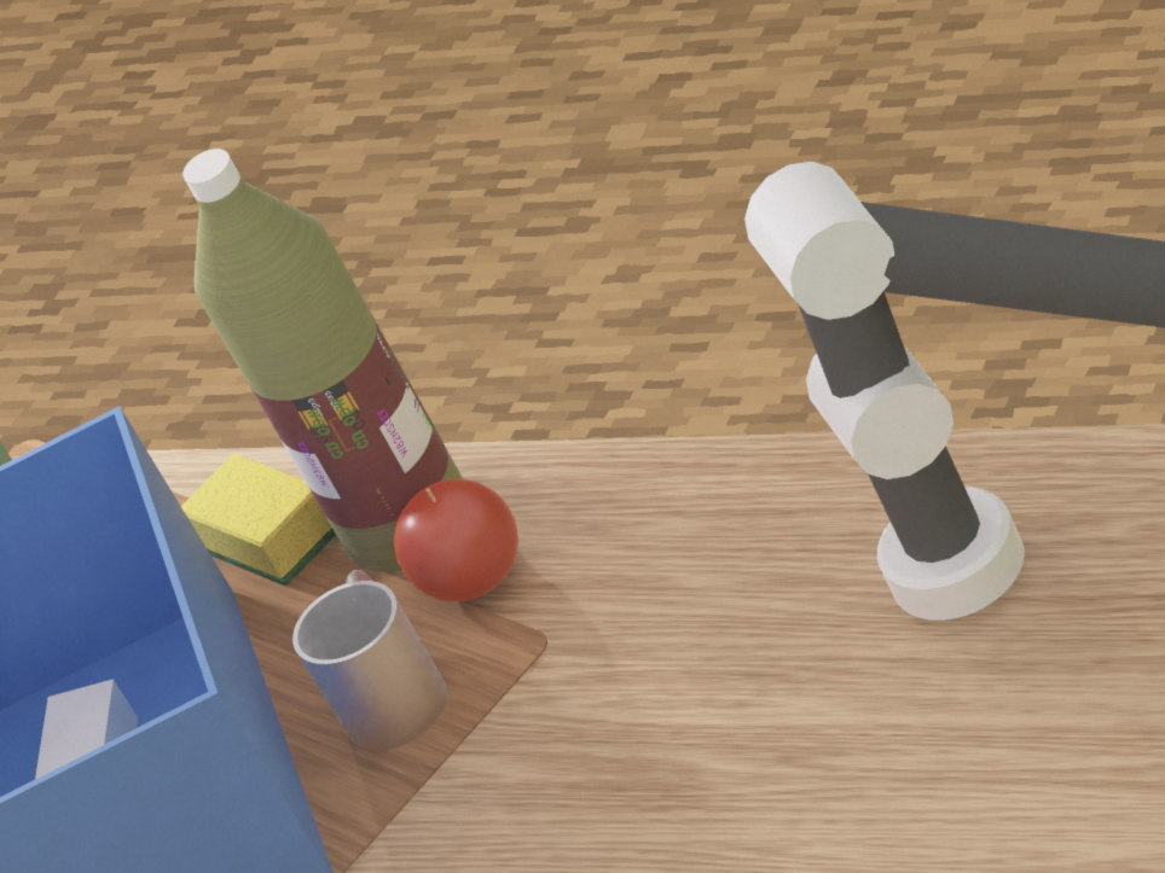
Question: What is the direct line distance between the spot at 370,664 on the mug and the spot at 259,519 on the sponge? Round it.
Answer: 22 centimetres

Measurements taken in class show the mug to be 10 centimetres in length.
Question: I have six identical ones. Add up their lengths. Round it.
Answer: 60 centimetres

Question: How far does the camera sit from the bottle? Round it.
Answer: 278 centimetres

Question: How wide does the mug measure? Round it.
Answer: 6 centimetres

